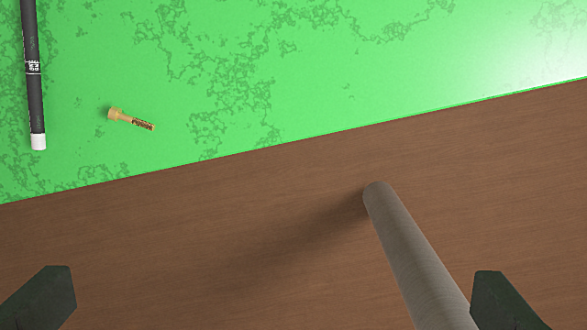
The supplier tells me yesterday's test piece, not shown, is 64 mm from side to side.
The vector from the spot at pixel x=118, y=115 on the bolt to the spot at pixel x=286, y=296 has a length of 1016 mm.
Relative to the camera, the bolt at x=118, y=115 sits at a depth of 311 mm.
